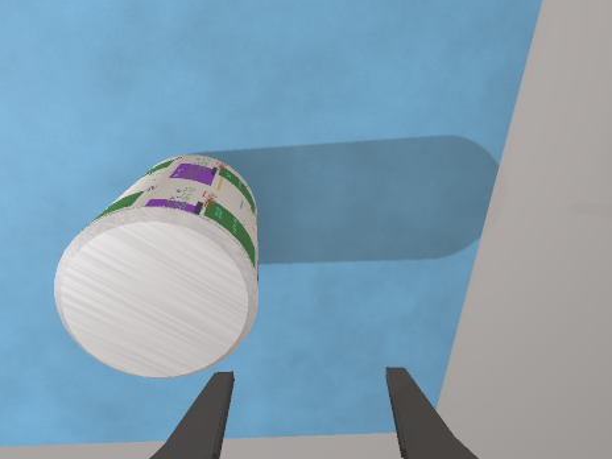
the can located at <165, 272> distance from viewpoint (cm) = 14.7
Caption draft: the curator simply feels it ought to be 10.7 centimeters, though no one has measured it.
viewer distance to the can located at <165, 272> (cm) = 14.7
